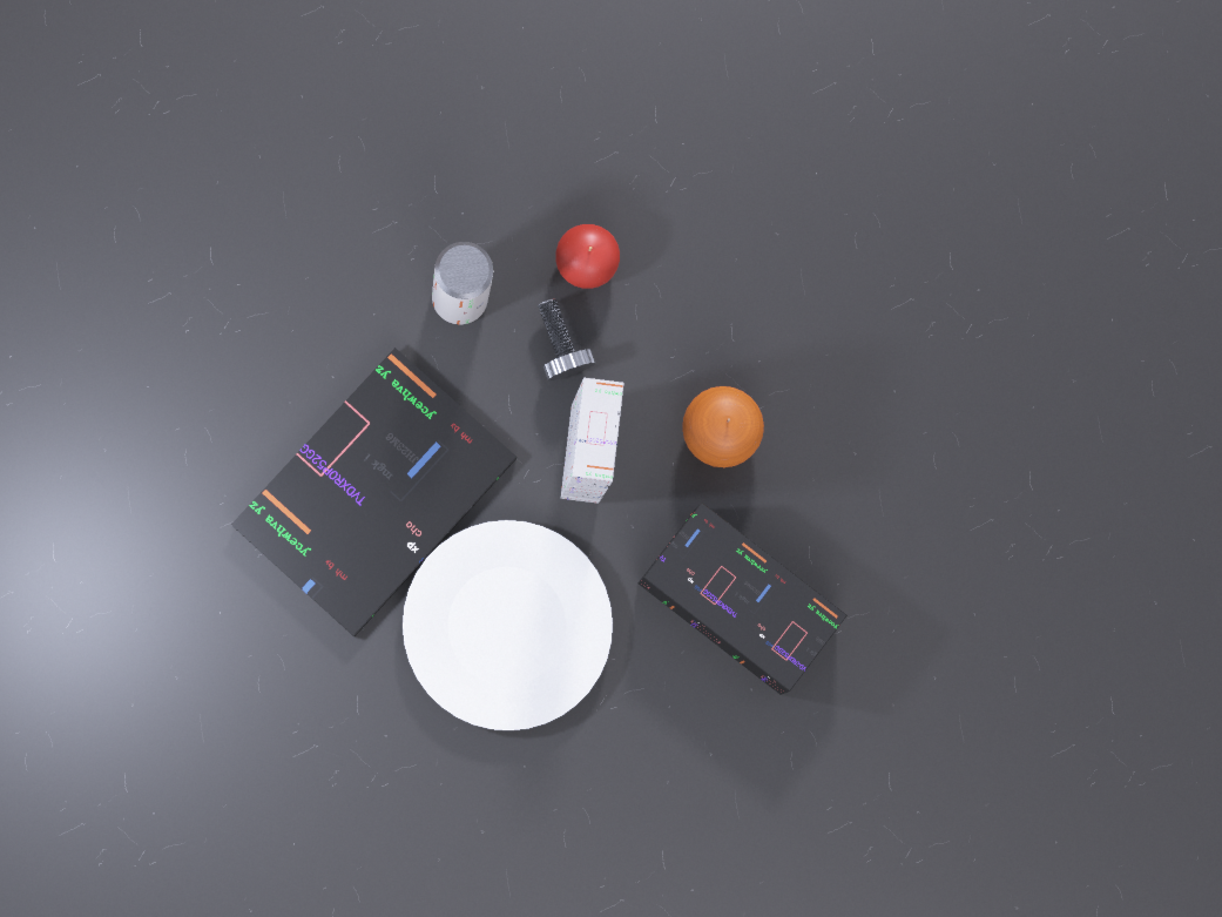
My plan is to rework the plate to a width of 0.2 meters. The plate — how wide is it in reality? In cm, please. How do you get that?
Distance ≈ 259.0 cm
Opposite edges: (415, 671), (600, 579)
Span in the image = sqrt((600 - 415)^2 + (671 - 579)^2) = 207 px
Focal length ≈ 2800 px
Real span = distance * span in the image / focal length = 259.0 * 207 / 2800 = 19.1 cm
